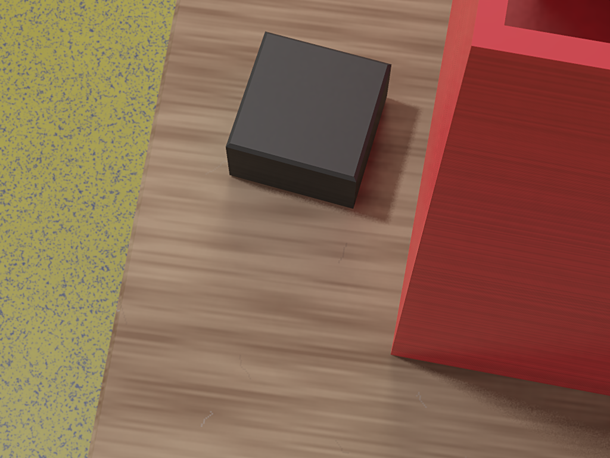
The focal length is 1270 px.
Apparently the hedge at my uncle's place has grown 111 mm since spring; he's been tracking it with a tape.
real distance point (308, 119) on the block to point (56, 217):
1054 mm
